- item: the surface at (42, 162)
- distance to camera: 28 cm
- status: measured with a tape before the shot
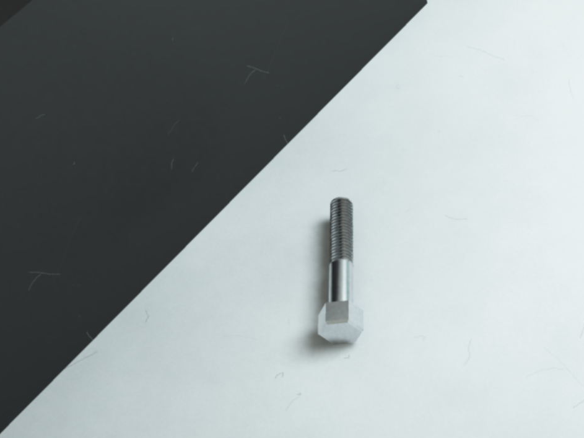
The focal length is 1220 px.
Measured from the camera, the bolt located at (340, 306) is 30 cm away.
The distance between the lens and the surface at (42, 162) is 28 cm.
